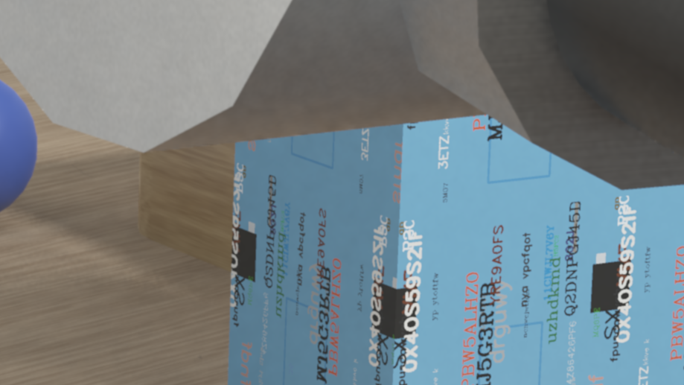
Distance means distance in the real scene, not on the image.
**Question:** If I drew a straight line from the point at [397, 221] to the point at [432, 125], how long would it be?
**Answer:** 20 millimeters.

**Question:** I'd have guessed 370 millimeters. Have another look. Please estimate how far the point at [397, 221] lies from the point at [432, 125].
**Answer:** 20 millimeters.

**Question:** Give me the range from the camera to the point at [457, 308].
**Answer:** 816 millimeters.

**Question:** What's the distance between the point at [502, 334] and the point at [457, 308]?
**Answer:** 13 millimeters.

